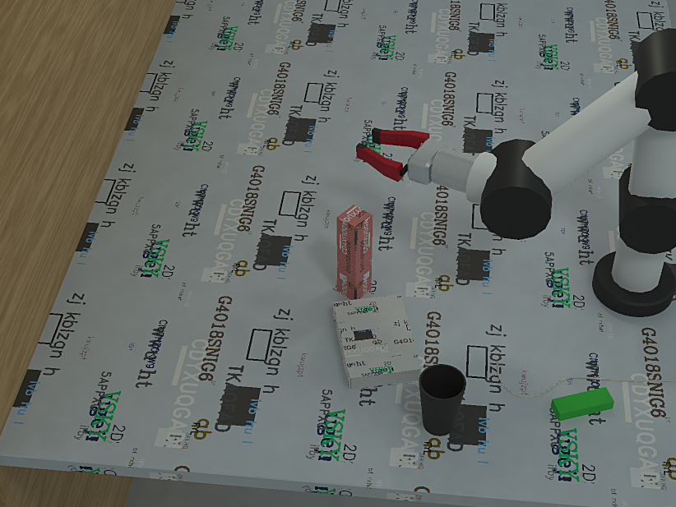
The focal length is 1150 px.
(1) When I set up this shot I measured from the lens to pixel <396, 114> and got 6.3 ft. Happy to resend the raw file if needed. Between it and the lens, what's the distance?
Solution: 6.3 ft.
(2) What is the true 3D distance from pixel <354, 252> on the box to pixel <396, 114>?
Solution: Around 1.5 ft.
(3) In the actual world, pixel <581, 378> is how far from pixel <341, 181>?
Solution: Around 1.7 ft.
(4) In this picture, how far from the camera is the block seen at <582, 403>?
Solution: Around 4.8 ft.
